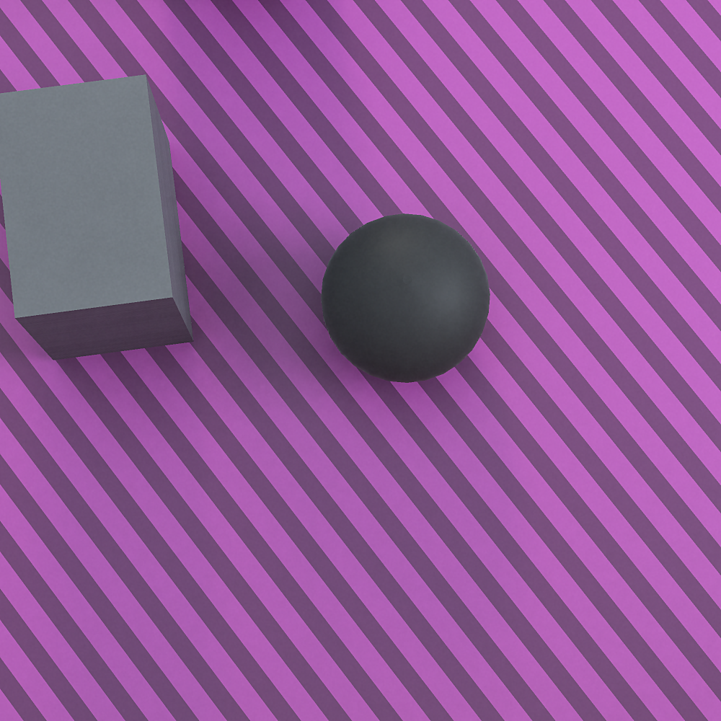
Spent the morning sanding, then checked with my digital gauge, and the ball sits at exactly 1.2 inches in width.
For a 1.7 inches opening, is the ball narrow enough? yes
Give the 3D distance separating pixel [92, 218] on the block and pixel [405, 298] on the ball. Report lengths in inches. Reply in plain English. Straight line: 2.2 inches.
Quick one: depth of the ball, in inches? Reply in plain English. 13.2 inches from the camera.
